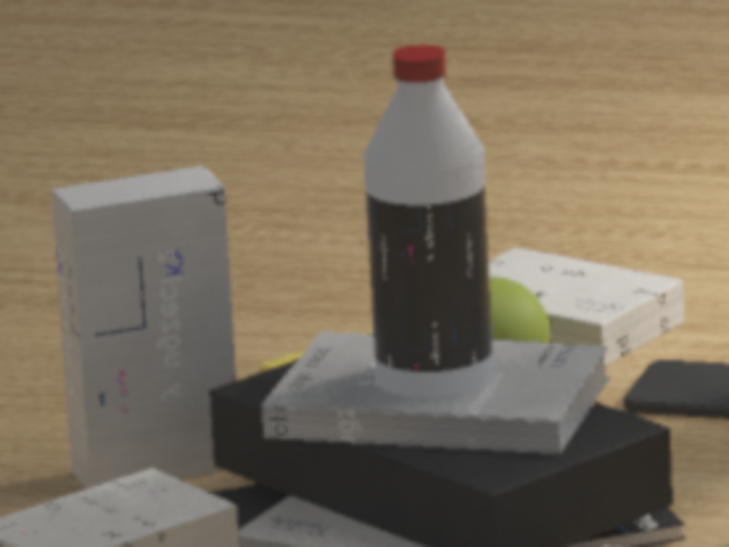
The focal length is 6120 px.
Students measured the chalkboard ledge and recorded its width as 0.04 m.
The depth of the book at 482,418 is 3.39 m.
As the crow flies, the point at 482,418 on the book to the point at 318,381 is 0.11 m.
